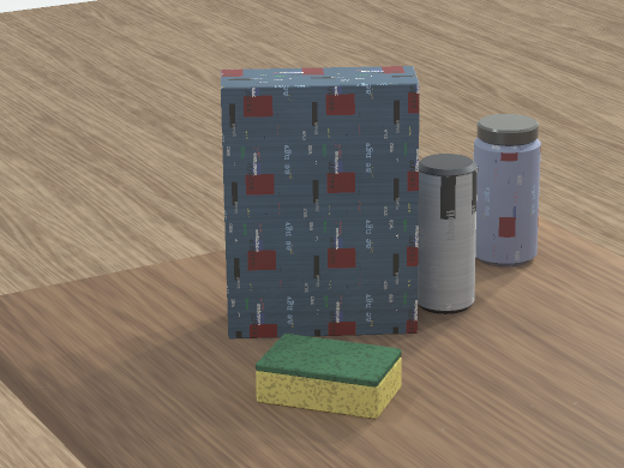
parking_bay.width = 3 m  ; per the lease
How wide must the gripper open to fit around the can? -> 0.05 m
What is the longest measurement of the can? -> 0.14 m
